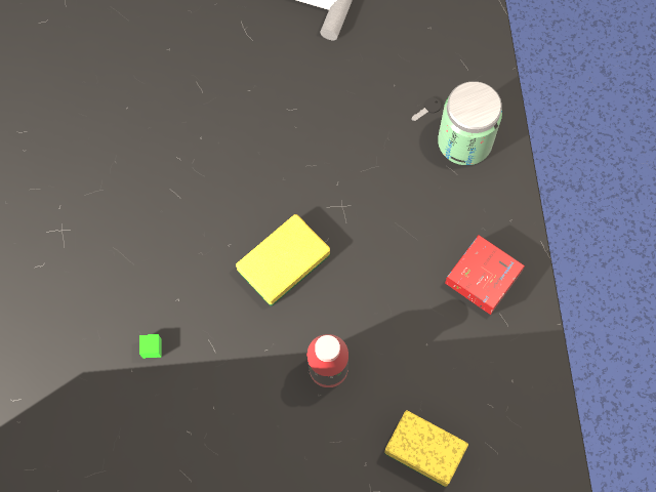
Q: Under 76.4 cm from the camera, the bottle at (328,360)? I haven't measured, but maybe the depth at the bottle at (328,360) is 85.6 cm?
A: no
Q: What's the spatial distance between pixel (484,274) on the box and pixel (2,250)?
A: 65.5 cm
